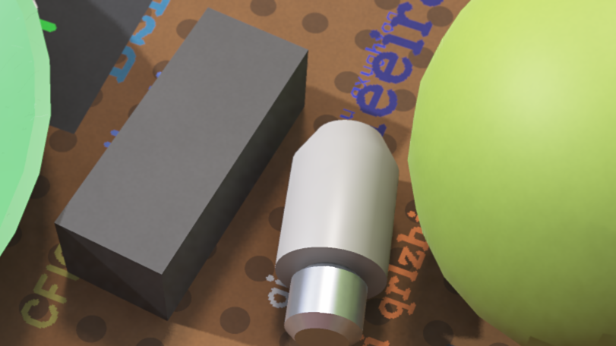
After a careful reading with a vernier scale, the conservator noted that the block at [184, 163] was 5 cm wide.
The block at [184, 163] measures 5 cm across.
